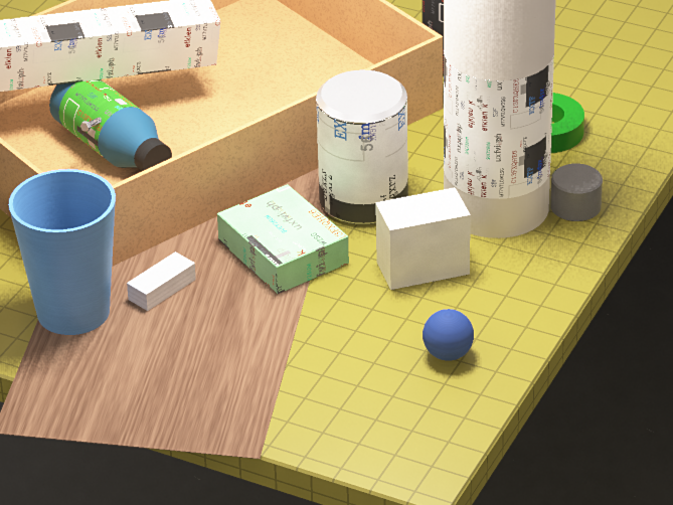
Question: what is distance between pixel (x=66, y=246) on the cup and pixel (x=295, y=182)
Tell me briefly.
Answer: Somewhere around 0.29 m.

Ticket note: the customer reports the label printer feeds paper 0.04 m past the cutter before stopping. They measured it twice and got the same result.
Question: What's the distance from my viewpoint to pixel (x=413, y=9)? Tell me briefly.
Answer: 2.47 m.

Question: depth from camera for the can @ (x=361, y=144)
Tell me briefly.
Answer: 2.15 m or so.

